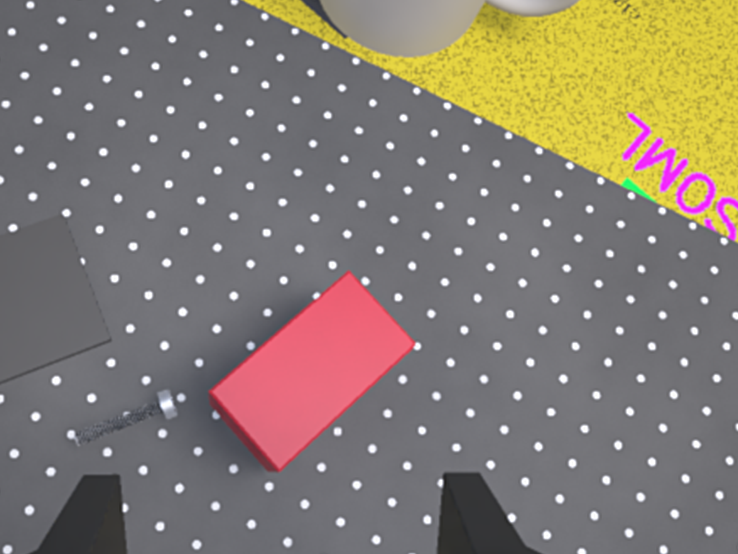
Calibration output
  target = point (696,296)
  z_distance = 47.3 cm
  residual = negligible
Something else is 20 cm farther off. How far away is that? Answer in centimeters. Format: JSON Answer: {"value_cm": 67.3}
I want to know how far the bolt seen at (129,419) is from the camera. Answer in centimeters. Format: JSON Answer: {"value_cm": 36.9}
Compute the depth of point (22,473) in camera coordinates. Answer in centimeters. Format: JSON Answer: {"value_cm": 36}
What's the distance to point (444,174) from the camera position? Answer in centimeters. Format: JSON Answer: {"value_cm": 45.9}
